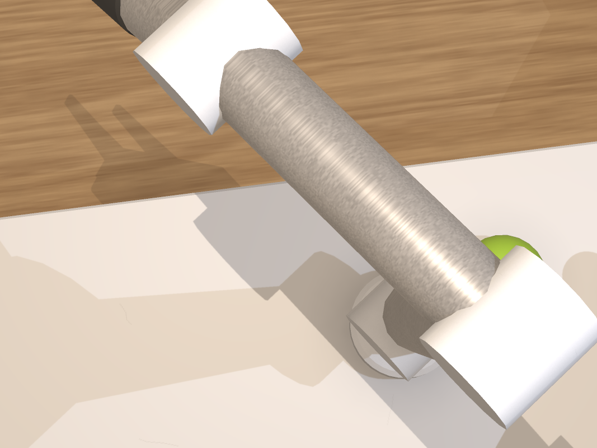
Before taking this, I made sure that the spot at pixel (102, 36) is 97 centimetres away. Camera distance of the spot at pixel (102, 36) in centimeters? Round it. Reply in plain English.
The depth of the spot at pixel (102, 36) is 97 centimetres.
